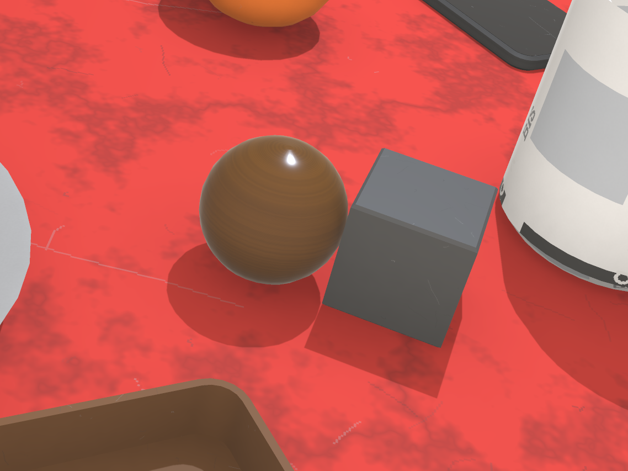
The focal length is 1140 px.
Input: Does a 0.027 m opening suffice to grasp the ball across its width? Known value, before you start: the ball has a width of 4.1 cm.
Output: No
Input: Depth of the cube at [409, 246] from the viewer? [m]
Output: 0.306 m
